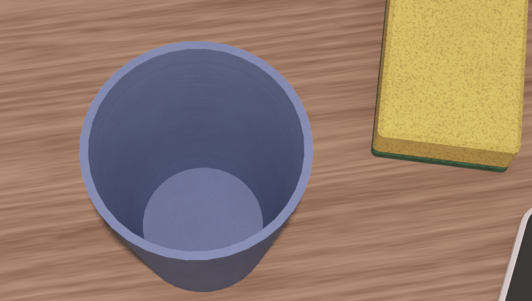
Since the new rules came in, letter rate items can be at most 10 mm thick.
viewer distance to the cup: 492 mm
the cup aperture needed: 80 mm
